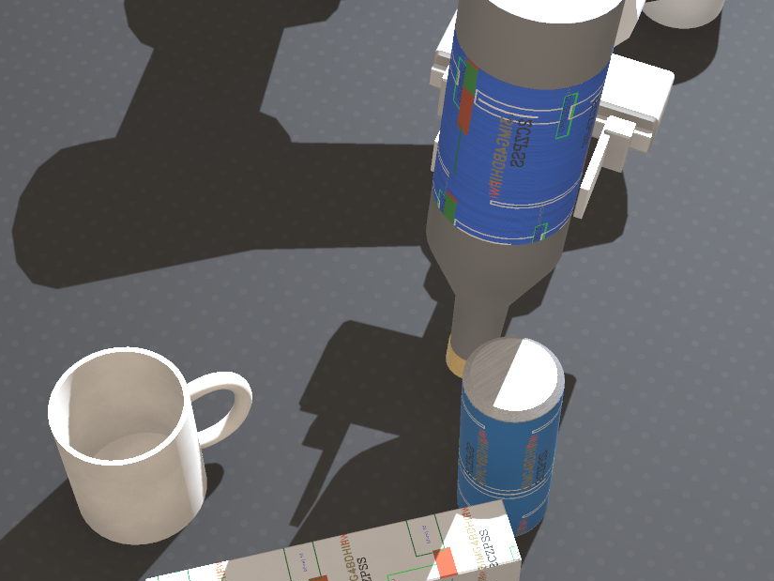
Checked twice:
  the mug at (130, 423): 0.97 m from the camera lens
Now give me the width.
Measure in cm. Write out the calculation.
Distance = 97.0 cm (as stated)
Edge pixels: (51, 395), (205, 473)
Size in pixels = √((205 − 51)² + (473 − 395)²) = 173 px
Focal length ≈ 1620 px
Real size = distance × size in pixels ÷ focal length = 97.0 × 173 ÷ 1620 = 10.4 cm
